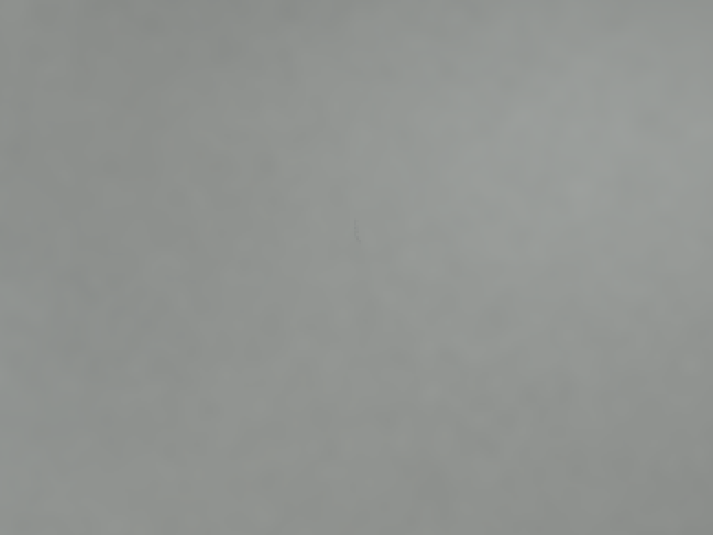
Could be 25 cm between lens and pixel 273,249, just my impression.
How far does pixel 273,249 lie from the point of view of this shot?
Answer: 22.4 cm
